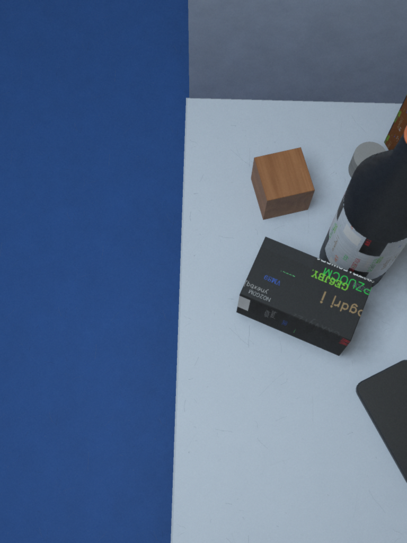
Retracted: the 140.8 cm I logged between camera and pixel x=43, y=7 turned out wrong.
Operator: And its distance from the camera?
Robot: 190.8 cm
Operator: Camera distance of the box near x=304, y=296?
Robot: 78.8 cm
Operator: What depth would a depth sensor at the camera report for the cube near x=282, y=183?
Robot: 84.5 cm
